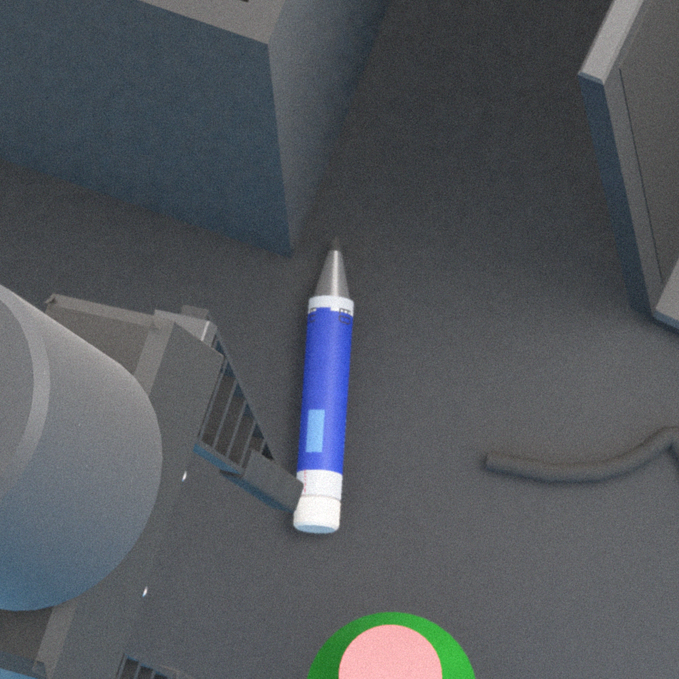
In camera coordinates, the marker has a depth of 1.26 meters.
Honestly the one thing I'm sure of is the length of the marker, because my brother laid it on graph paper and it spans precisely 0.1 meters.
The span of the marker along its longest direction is 0.1 meters.
